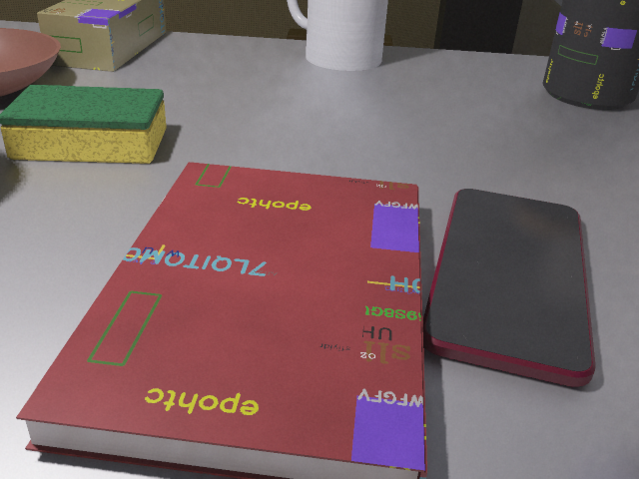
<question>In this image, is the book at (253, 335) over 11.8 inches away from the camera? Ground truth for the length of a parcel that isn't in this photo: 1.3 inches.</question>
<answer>no</answer>
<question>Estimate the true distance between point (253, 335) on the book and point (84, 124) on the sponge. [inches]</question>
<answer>I get 8.5 inches.</answer>
